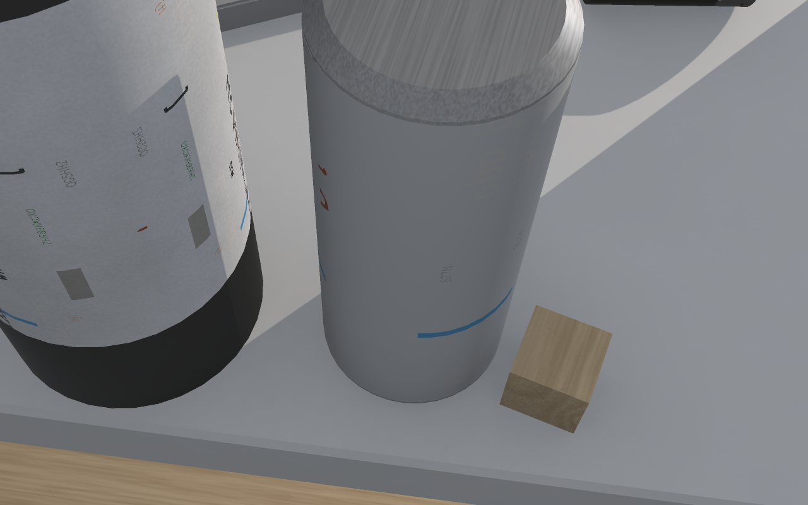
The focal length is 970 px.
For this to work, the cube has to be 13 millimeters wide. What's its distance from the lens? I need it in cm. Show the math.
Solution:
Actual size ~ 2.2 cm
Opposite edges: (516, 354), (594, 384)
Size in the image = sqrt((594 - 516)**2 + (384 - 354)**2) = 84 px
Depth = focal length * actual size / size in the image = 970 * 2.2 / 84 = 25.4 cm
